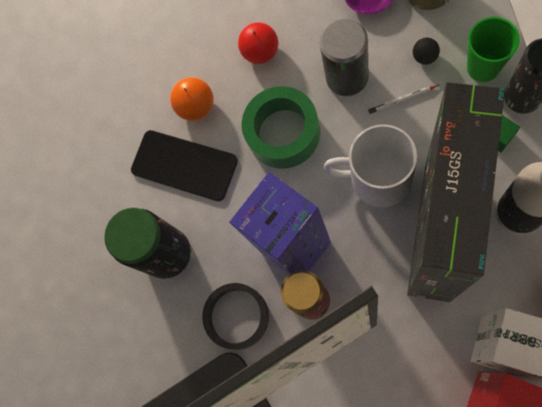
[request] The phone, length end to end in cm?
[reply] 16
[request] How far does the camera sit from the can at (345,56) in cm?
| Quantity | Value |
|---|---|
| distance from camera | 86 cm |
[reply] 86
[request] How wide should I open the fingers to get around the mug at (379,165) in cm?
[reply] 10.1
